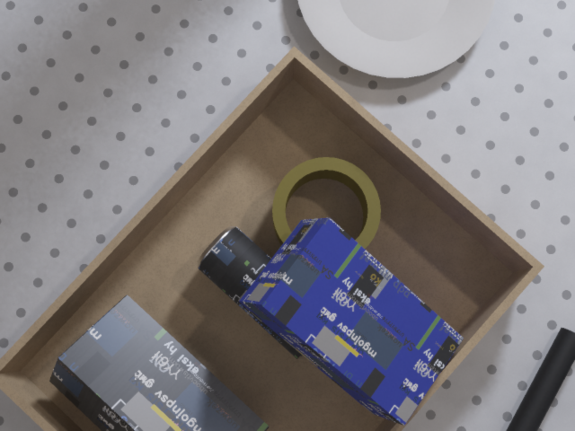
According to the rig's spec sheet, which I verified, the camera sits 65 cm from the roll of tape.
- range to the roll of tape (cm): 65
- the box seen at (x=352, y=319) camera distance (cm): 58
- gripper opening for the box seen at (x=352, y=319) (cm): 8
